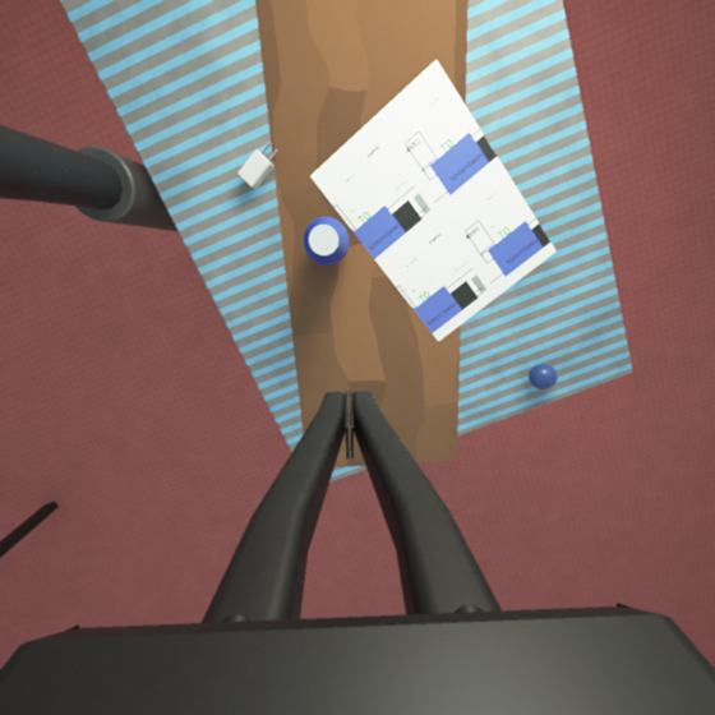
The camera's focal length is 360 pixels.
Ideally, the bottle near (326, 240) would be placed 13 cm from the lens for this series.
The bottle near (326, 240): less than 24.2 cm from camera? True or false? False
